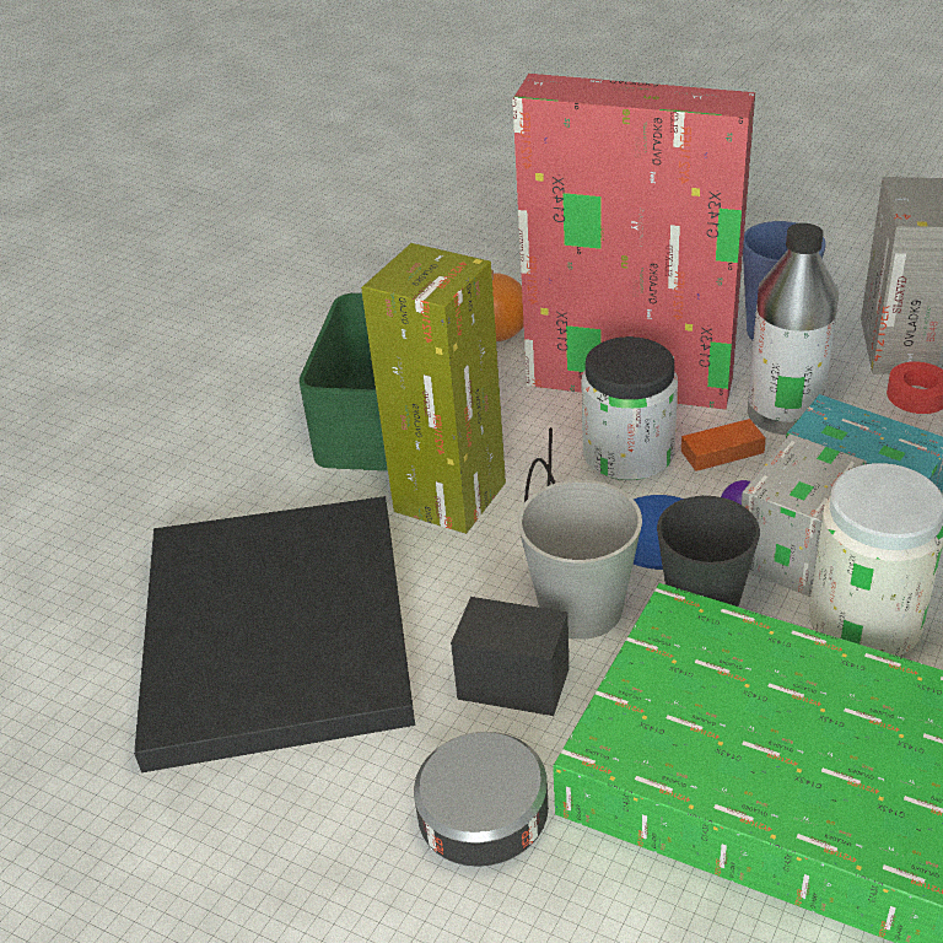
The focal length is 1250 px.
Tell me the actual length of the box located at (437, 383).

That's around 23 centimeters.

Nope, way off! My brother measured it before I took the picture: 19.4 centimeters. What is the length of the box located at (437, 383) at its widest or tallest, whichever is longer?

It's 19.4 centimeters long.

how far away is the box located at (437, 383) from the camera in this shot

Depth: 78.8 centimeters.

